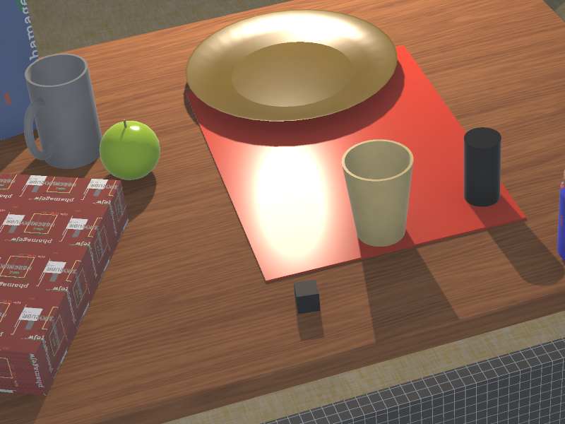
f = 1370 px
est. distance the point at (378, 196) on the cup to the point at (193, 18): 1.8 metres
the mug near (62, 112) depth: 1.5 metres
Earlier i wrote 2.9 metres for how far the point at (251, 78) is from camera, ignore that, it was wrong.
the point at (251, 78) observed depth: 1.7 metres
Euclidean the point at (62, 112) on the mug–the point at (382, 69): 0.4 metres
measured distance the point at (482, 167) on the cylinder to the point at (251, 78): 0.4 metres
